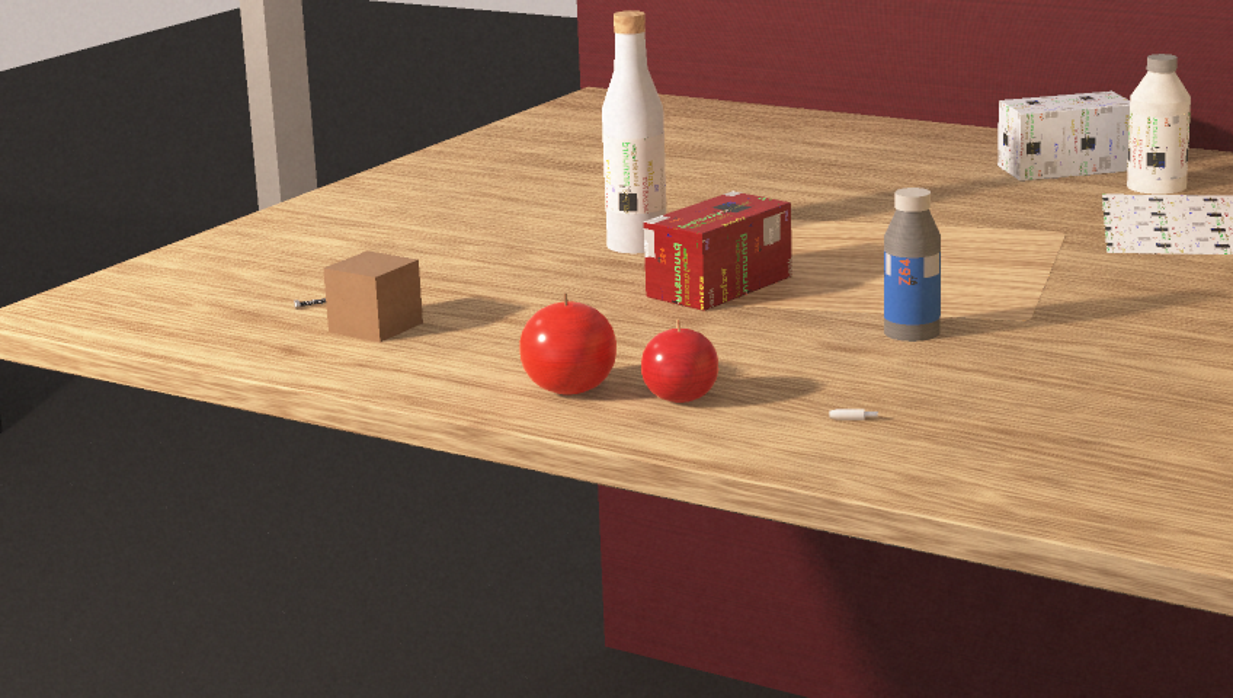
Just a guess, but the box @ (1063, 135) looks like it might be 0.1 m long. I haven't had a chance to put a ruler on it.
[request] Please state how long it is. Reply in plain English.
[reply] I make the box @ (1063, 135) about 0.14 m.
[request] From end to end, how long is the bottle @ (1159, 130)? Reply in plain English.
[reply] around 0.14 m
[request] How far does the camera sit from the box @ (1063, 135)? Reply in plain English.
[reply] It's 2.42 m away.
